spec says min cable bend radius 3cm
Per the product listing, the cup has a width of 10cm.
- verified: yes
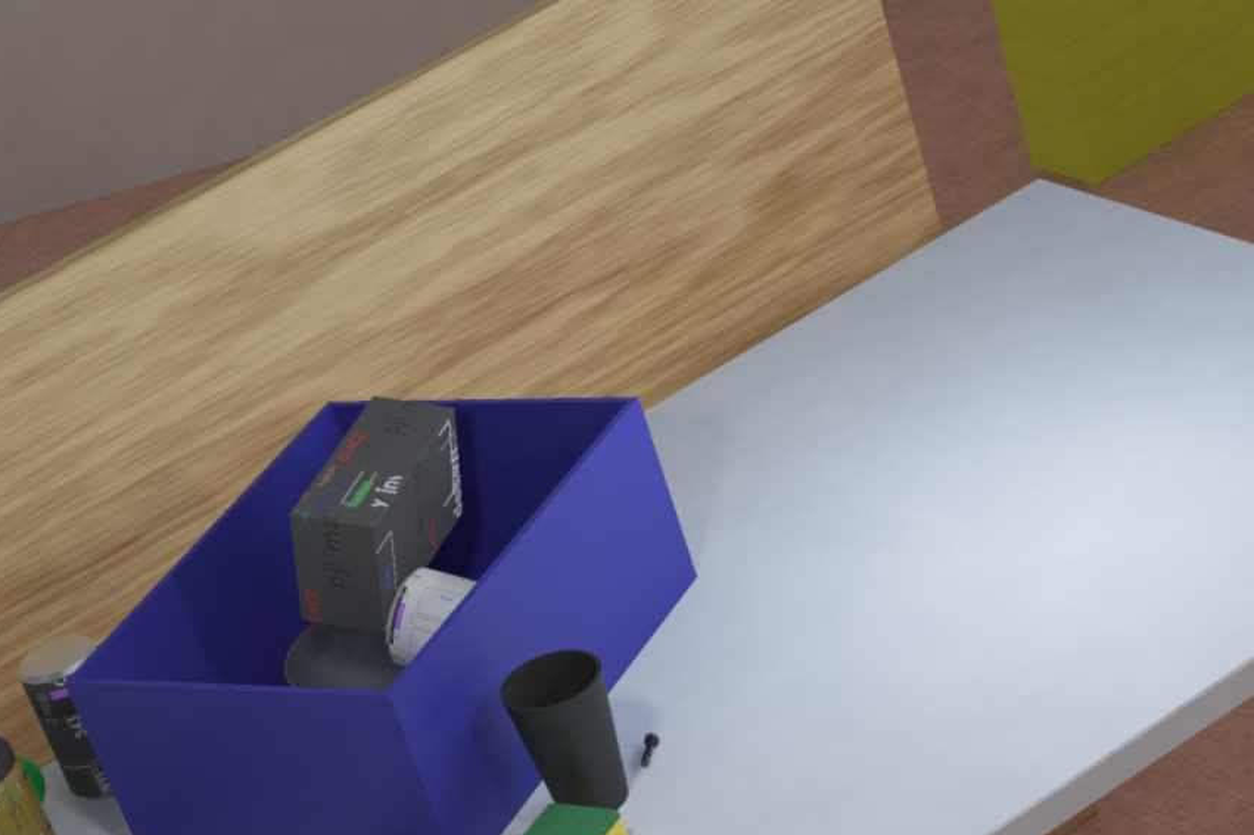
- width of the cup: 10cm
